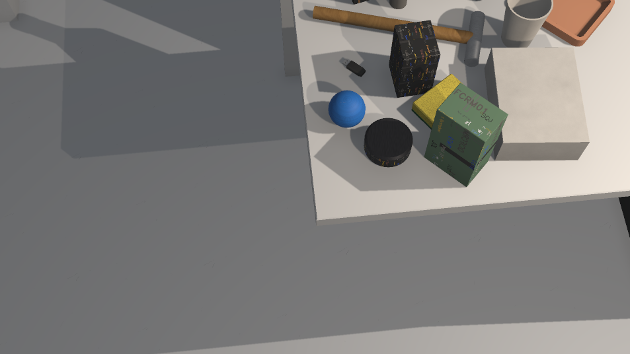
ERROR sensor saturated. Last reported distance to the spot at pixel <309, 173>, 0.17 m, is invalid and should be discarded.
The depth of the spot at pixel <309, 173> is 2.46 m.
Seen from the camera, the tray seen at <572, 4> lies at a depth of 1.57 m.
